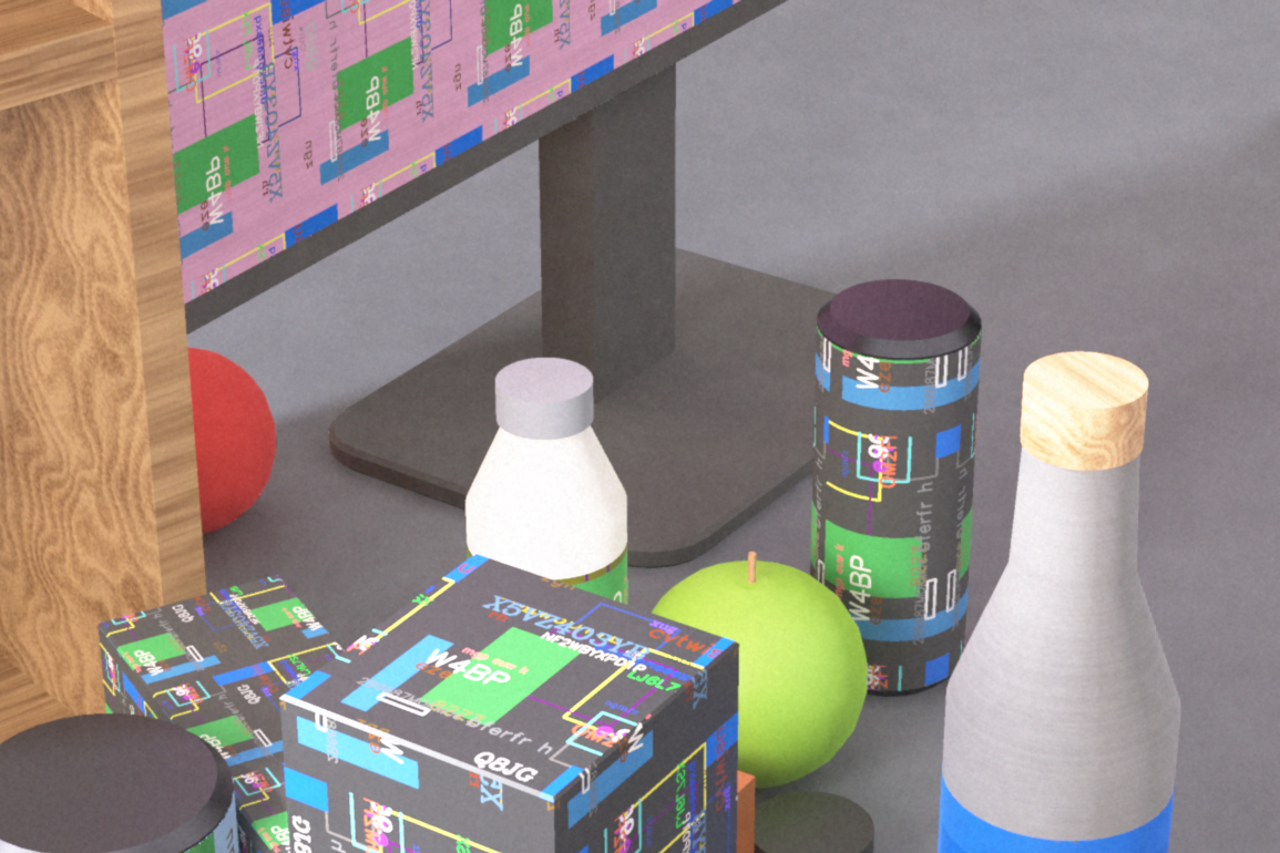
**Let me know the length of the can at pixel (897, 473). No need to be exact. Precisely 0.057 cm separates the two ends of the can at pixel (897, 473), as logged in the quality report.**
Roughly 14 cm. The 0.057 cm figure must have the wrong number or unit.

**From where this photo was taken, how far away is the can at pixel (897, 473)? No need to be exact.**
104 cm.

